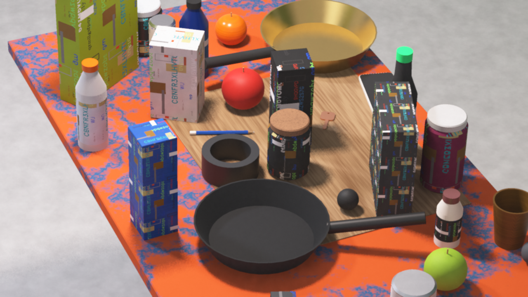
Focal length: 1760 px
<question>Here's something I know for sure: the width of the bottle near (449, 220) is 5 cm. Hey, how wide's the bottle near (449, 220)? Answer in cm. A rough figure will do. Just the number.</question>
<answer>5</answer>
